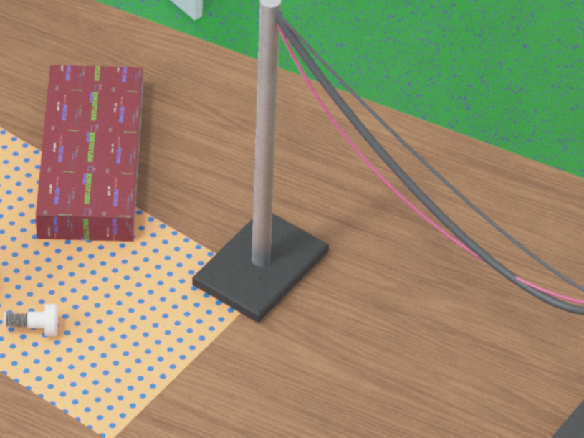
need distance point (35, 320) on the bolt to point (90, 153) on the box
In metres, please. 0.21
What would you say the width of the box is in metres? 0.1
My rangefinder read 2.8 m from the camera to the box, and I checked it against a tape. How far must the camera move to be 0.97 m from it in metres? 1.83
